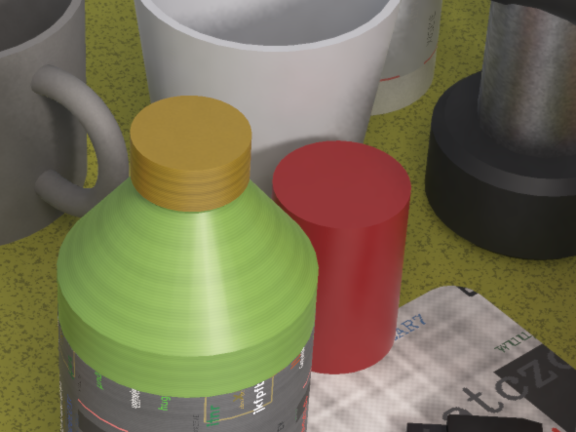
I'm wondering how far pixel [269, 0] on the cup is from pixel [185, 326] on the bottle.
Measured in 3D, the distance from pixel [185, 326] on the bottle to pixel [269, 0] on the cup is 221 millimetres.
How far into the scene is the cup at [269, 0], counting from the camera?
The cup at [269, 0] sits 734 millimetres from the camera.
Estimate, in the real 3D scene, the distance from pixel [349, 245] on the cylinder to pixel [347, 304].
The 3D distance between pixel [349, 245] on the cylinder and pixel [347, 304] comes to 24 millimetres.
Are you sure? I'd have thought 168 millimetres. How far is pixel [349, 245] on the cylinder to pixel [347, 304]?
Pixel [349, 245] on the cylinder and pixel [347, 304] are 24 millimetres apart.
